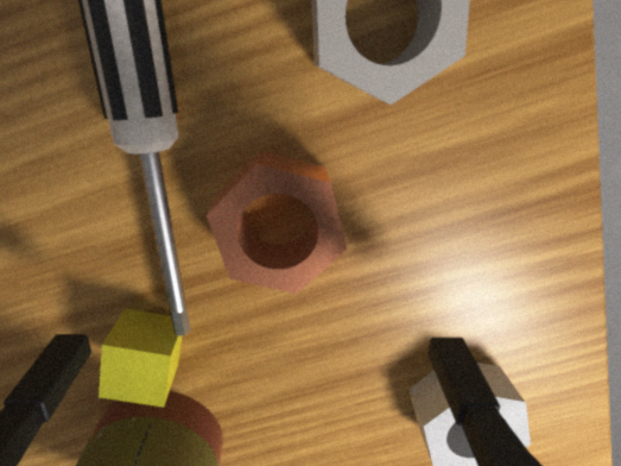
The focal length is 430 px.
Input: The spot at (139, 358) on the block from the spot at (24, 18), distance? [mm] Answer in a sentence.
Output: The spot at (139, 358) on the block and the spot at (24, 18) are 110 millimeters apart.
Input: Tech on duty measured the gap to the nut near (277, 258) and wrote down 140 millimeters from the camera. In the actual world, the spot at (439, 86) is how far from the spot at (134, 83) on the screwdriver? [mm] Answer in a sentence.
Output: Between the spot at (134, 83) on the screwdriver and the spot at (439, 86), the distance is 89 millimeters.
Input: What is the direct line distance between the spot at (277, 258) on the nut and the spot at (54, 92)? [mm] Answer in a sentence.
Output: Taking depth into account, the spot at (277, 258) on the nut and the spot at (54, 92) are 85 millimeters apart.
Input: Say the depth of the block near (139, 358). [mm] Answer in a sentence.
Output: Seen from the camera, the block near (139, 358) lies at a depth of 139 millimeters.
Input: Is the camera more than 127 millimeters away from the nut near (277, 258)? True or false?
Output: True.
